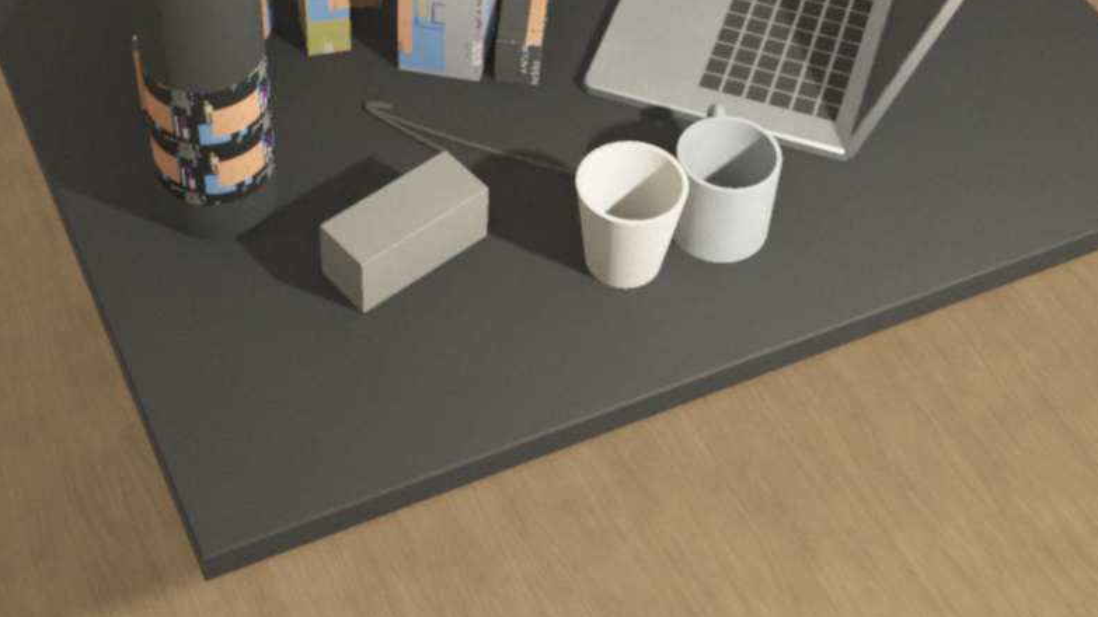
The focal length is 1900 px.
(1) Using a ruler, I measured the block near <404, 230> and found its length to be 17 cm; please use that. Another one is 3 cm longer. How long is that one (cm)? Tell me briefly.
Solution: That comes to 20 cm.
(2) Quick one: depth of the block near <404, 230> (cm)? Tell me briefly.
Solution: The camera is 177 cm from the block near <404, 230>.
